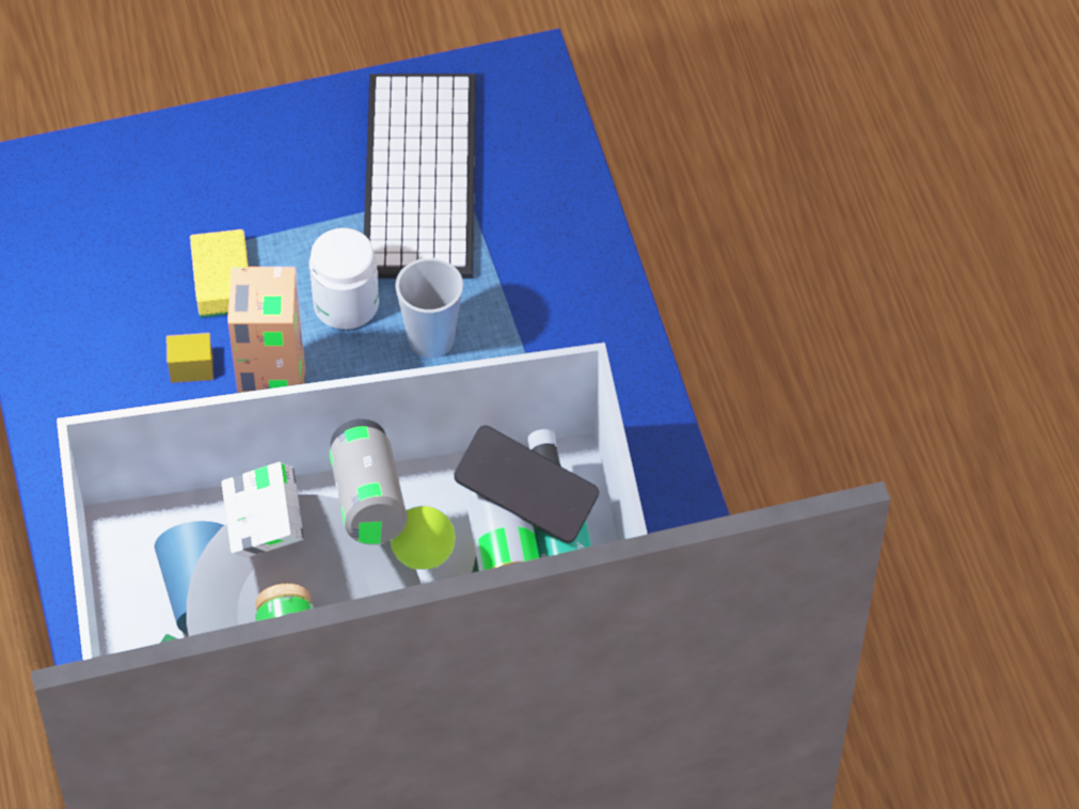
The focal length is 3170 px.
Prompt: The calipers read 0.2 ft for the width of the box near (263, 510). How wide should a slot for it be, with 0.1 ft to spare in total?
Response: 0.3 ft

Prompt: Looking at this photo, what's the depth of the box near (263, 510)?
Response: 8.3 ft

